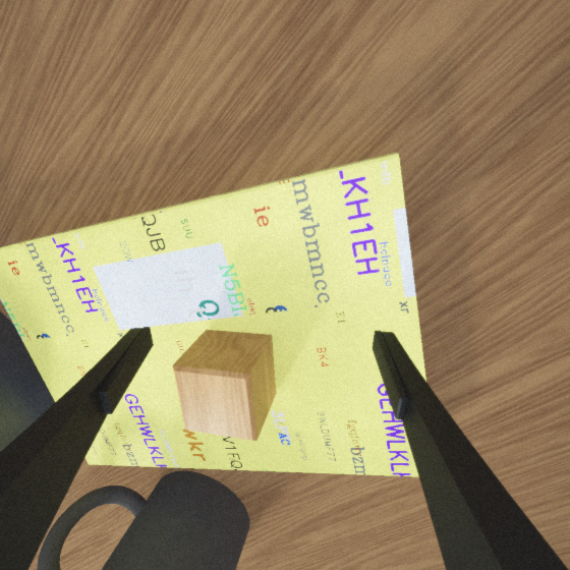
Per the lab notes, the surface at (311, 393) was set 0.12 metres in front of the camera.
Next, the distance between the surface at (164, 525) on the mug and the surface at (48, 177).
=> 0.155 metres
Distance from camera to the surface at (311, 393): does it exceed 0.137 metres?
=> no
